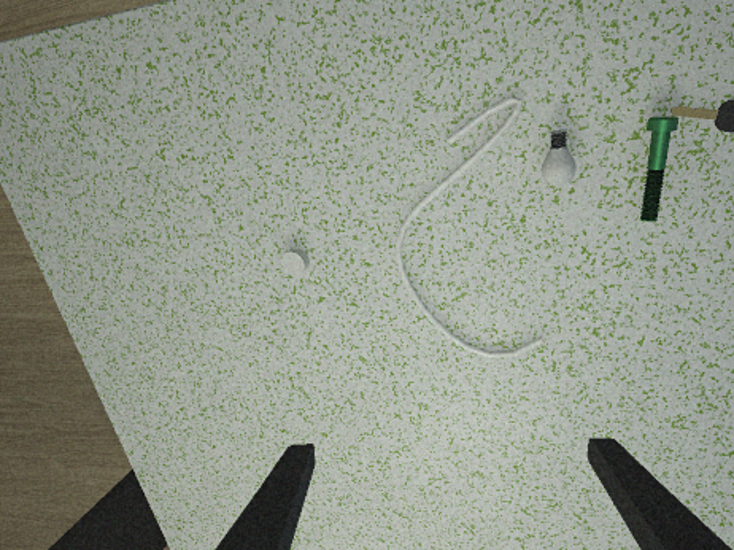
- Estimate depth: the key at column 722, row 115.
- 28.7cm
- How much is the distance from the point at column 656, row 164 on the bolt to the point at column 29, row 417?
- 264.7cm
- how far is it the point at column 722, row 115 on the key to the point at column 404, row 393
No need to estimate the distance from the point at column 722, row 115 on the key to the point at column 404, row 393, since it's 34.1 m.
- That 34.1 m doesn't fit this picture. I'd estimate 34.1cm.
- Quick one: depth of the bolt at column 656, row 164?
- 29.9cm
